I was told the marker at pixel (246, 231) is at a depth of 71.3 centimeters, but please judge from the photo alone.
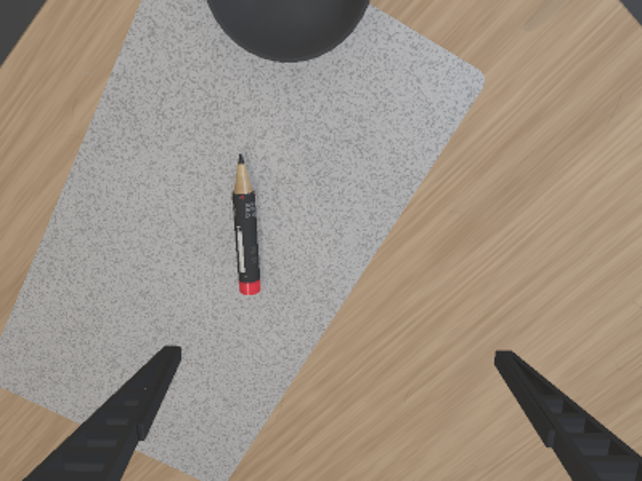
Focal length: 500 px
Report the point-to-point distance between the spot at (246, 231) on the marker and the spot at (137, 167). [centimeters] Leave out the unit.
10.7

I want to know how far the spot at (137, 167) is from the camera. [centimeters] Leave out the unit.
40.7

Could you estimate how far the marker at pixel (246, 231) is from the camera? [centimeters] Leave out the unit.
40.6

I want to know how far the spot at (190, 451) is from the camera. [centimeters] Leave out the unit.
50.6

